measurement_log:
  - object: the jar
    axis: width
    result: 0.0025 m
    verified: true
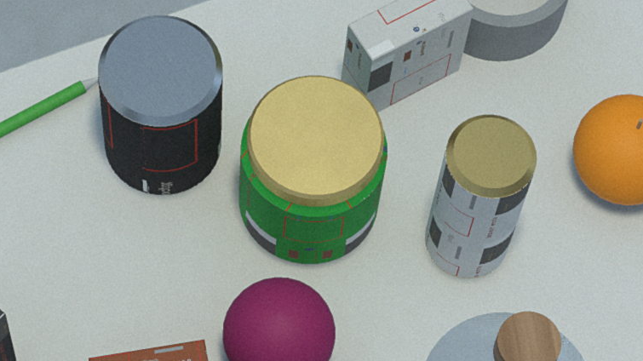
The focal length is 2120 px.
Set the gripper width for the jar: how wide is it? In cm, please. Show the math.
0.0025 m can't be right, so I'll go by the picture.
Distance ≈ 126.1 cm
Opposite edges: (240, 166), (384, 172)
Size in pixels = √((384 - 240)² + (172 - 166)²) = 144 px
Physical size = distance · size in pixels / focal length = 126.1 · 144 / 2120 = 8.6 cm
